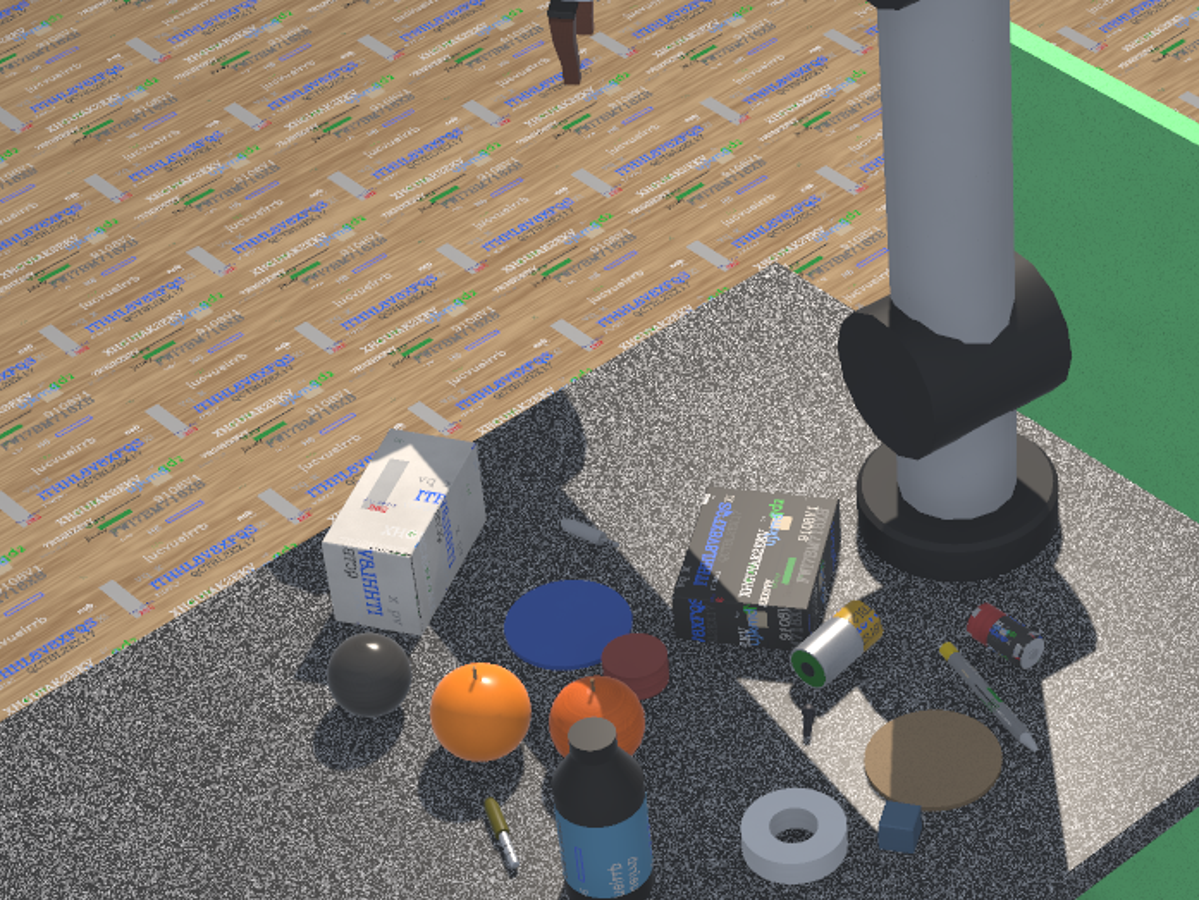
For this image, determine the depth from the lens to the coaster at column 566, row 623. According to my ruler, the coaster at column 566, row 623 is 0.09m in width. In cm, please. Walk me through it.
Physical size ≈ 9.0 cm, as given
Edges: (504, 625), (632, 625)
Size in pixels = 632 - 504 = 128 px
Focal length ≈ 3650 px
Depth = focal length * physical size / size in pixels = 3650 * 9.0 / 128 = 256.6 cm
